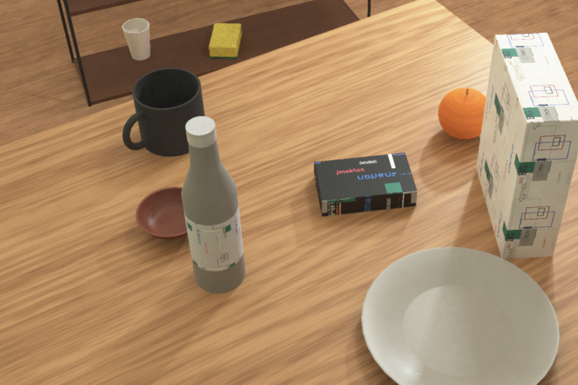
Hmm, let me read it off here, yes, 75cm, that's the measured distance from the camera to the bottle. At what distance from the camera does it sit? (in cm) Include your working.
Depth = 75.0 cm (your figure)
No estimate is needed, so the answer is 75.0 cm.
